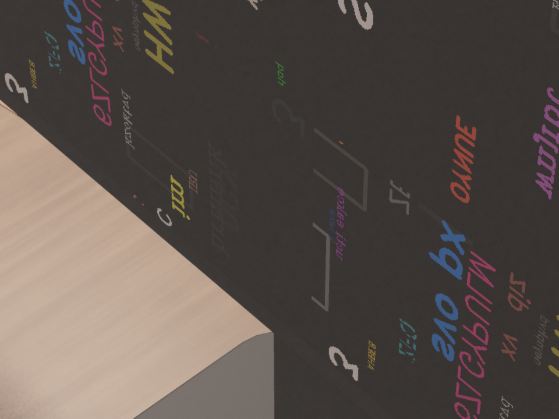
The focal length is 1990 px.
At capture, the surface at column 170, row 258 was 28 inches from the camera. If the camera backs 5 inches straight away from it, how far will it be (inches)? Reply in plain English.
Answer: Going by the figure you gave, it's 33 inches.
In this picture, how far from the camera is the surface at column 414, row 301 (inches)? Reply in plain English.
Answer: The distance between the lens and the surface at column 414, row 301 is 18.7 inches.
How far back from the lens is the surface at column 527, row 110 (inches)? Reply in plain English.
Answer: The depth at the surface at column 527, row 110 is 15.8 inches.
